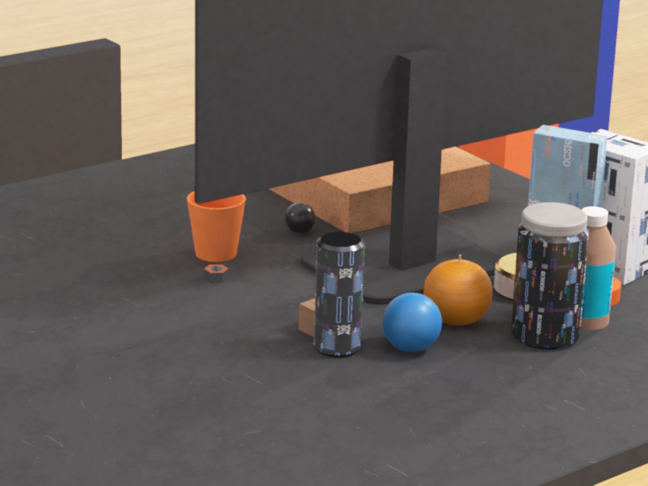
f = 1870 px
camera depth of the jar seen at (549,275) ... 2.09 metres
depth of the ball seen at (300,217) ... 2.41 metres
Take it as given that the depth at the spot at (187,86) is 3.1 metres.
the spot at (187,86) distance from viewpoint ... 3.1 metres
